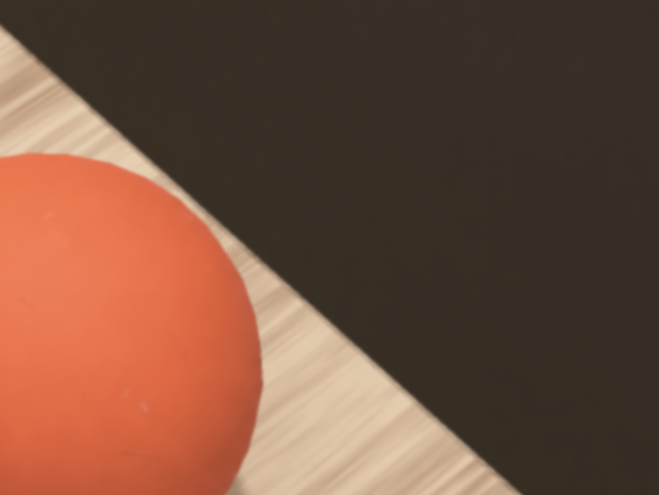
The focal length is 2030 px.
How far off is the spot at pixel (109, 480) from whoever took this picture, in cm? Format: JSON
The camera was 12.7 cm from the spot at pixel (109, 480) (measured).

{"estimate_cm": 12.7}

